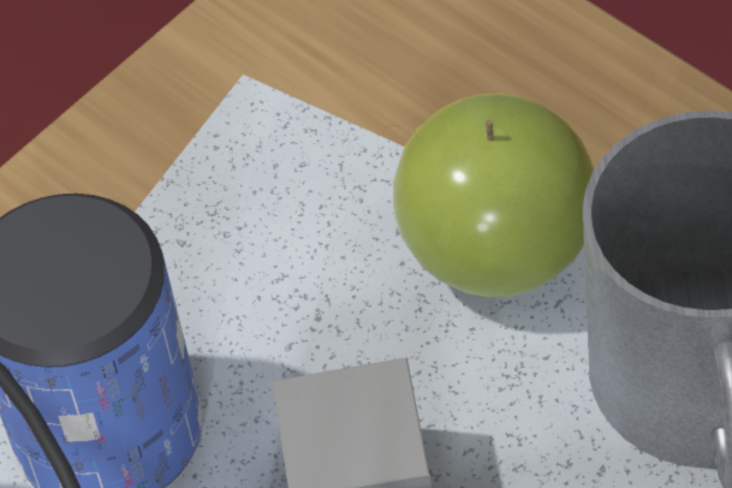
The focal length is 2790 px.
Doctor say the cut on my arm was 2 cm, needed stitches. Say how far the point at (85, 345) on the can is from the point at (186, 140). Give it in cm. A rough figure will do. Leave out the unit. 20
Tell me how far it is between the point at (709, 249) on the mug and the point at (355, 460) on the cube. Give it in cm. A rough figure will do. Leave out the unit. 17
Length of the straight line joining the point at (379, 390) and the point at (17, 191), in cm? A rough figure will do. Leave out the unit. 21
